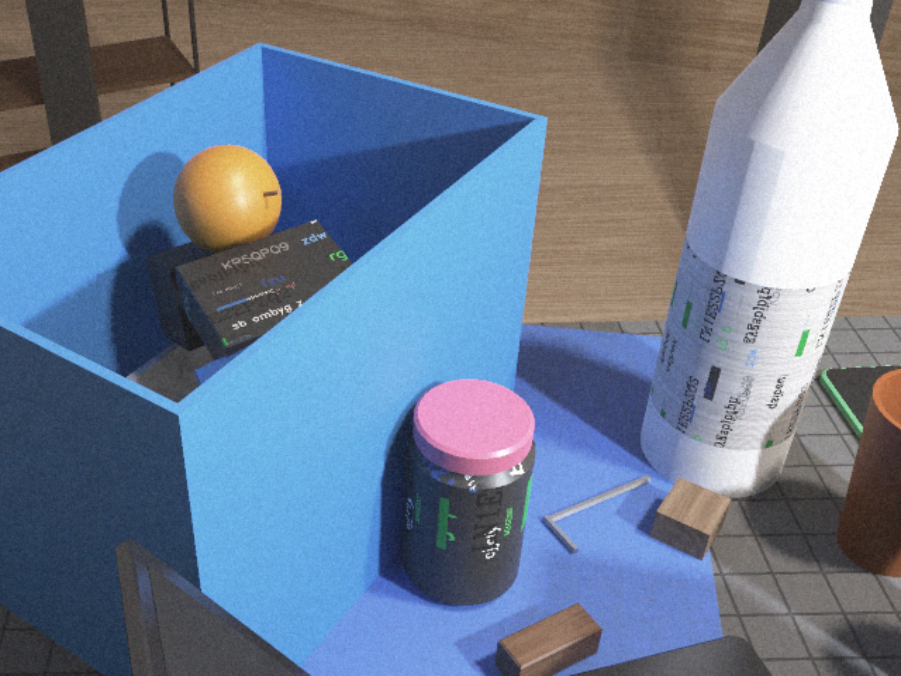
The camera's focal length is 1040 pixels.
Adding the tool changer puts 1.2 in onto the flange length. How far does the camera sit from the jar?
20 in
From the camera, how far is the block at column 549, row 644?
21 in
